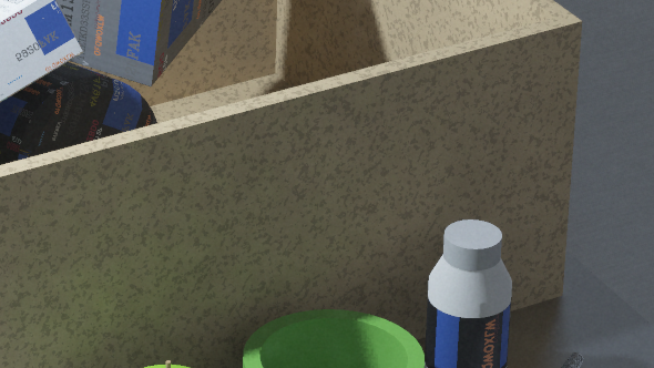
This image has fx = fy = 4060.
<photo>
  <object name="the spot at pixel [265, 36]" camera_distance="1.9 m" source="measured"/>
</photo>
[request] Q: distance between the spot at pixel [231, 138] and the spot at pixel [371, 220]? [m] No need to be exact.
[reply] 0.1 m
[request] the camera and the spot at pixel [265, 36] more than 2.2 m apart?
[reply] no
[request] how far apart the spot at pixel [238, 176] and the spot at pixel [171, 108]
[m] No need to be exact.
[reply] Straight line: 0.3 m.
